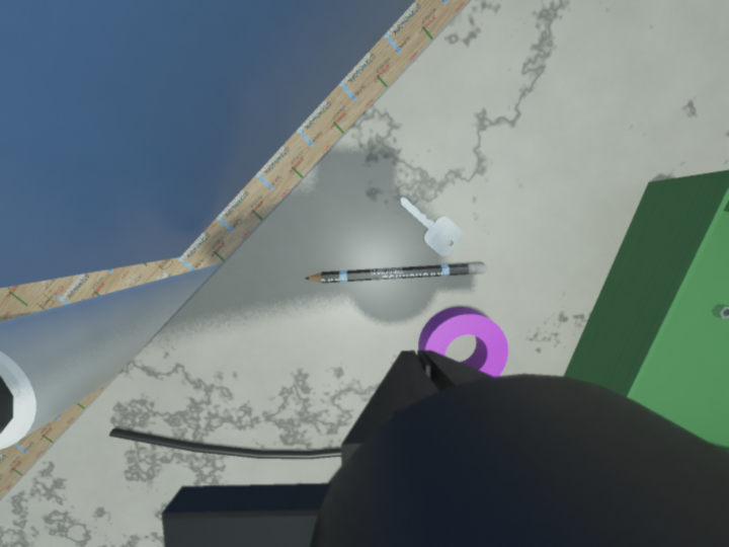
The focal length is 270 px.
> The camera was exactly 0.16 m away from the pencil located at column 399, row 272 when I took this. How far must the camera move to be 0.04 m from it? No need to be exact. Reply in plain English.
It works out to 0.12 m.
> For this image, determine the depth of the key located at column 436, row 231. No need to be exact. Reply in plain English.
It's 0.16 m away.
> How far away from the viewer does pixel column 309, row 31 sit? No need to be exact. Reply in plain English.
The camera is 0.44 m from pixel column 309, row 31.
